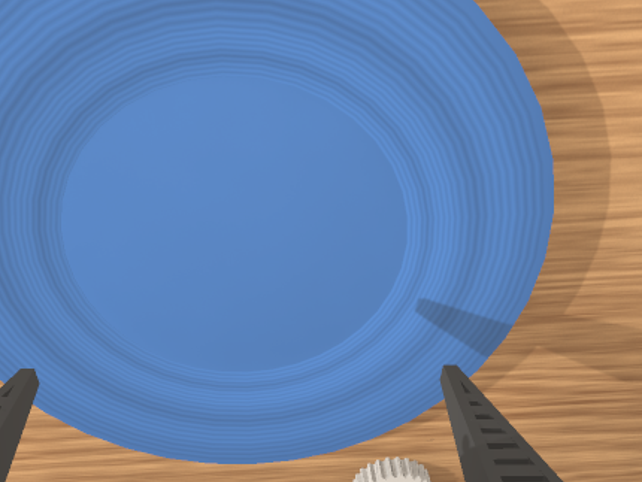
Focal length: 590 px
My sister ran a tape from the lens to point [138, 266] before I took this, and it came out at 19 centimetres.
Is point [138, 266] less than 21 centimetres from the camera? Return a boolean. true
